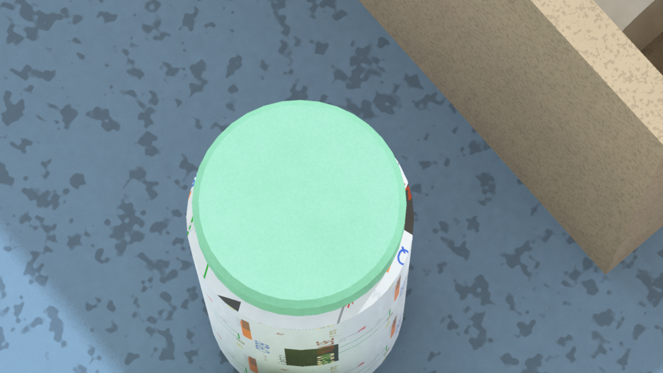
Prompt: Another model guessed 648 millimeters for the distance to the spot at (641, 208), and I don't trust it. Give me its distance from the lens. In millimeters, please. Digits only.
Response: 790

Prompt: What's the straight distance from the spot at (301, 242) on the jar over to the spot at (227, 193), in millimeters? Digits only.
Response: 25

